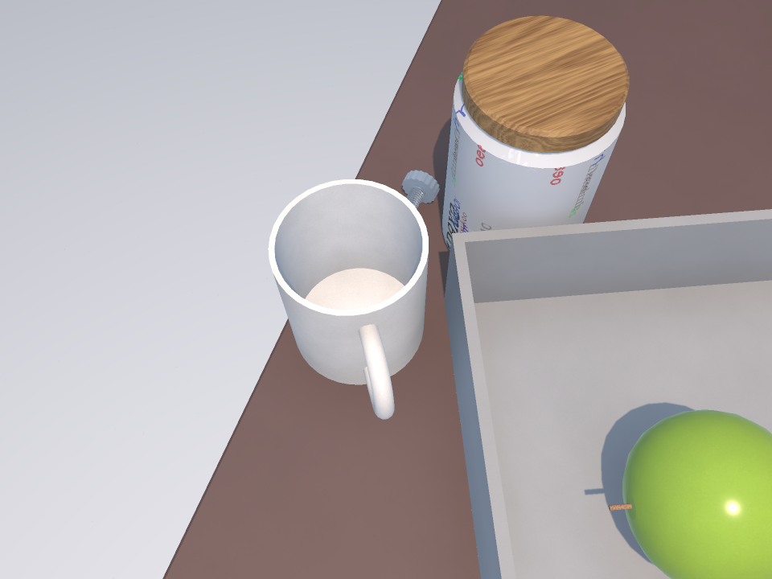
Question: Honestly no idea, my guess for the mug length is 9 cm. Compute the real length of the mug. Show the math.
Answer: Distance ≈ 37.6 cm
Edges: (340, 382), (353, 179)
Size in the image = √((353 - 340)² + (382 - 179)²) = 203 px
Focal length ≈ 690 px
Physical size = distance · size in the image / focal length = 37.6 · 203 / 690 = 11.1 cm
